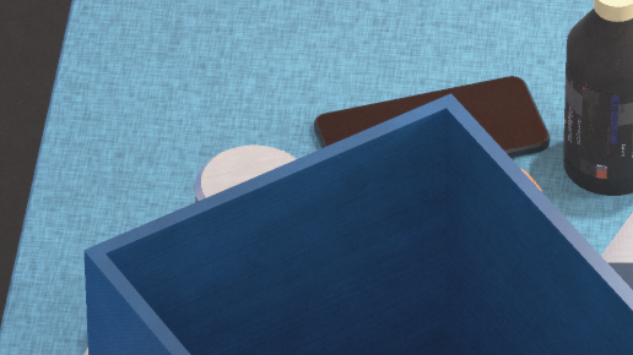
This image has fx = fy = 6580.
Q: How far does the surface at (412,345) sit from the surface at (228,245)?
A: 0.21 meters
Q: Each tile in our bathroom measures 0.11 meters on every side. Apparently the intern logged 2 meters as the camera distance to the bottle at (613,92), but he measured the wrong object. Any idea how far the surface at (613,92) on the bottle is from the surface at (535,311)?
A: 0.25 meters
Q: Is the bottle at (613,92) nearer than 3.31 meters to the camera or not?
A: no
